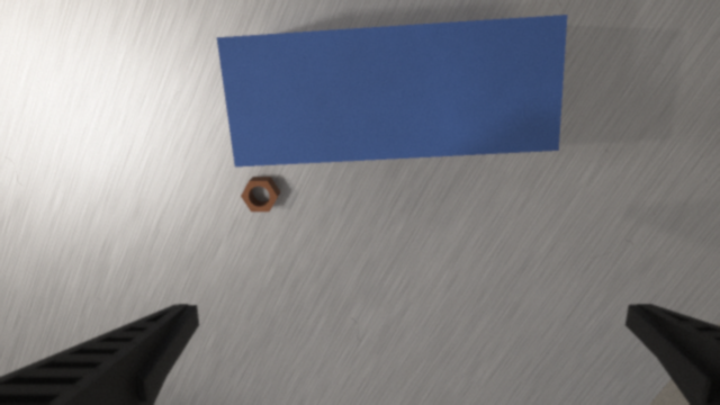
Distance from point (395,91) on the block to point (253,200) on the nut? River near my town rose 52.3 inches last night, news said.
4.1 inches
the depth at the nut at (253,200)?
9.7 inches
